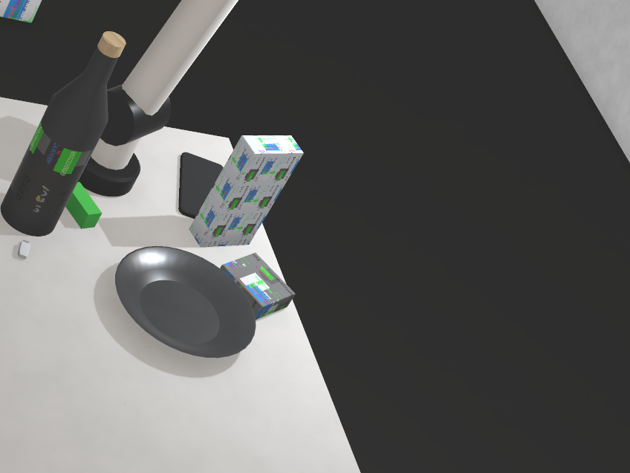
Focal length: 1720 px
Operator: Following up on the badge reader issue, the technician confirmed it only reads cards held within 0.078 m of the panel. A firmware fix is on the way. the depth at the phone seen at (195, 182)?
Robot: 2.46 m
